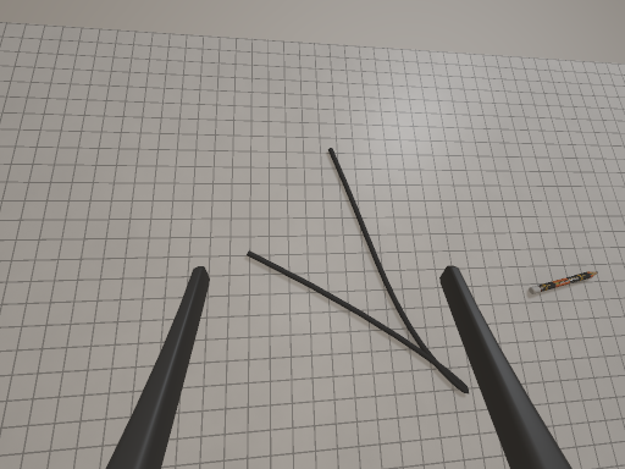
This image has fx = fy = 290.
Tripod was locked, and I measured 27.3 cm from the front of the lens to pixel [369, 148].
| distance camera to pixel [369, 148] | 27.3 cm |
